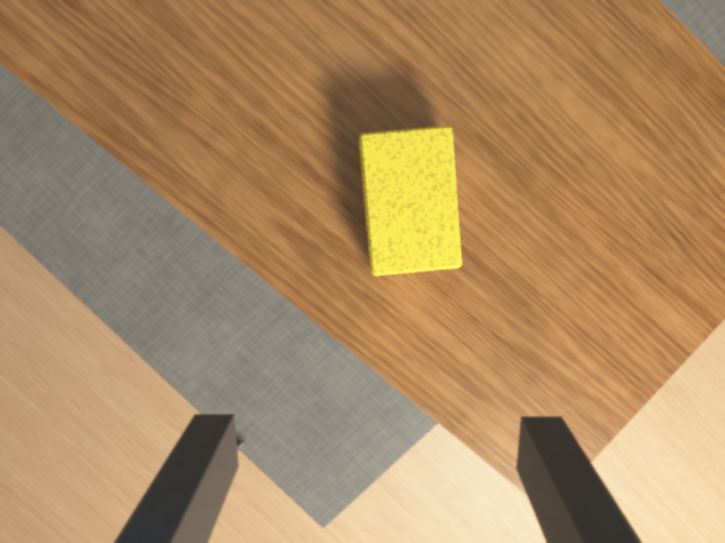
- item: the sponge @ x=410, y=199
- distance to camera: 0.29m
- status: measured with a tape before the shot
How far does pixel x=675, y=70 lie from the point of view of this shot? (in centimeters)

around 31.1 cm

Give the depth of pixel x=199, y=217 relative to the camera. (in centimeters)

around 31.1 cm

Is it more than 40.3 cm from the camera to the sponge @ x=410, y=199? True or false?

false

